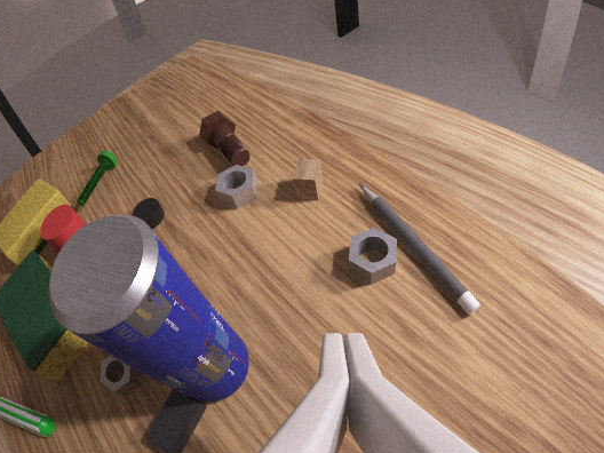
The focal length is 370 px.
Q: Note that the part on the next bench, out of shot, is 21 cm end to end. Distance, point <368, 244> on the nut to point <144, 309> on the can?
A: 17.5 cm
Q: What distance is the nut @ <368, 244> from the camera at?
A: 26 cm
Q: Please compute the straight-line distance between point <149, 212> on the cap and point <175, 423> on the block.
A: 18.1 cm
